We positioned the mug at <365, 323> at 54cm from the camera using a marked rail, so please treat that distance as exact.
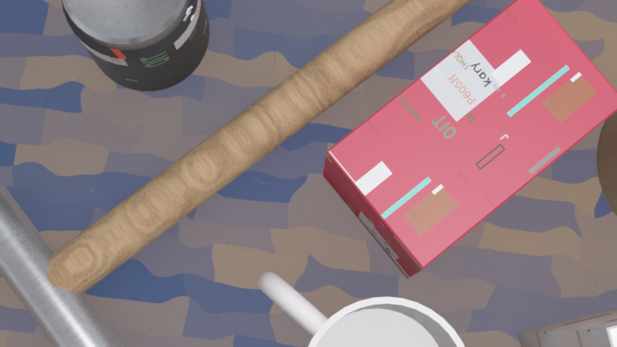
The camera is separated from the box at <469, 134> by 48cm.
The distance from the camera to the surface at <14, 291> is 53cm.
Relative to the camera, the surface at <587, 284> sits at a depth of 55cm.
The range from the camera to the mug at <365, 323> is 54cm.
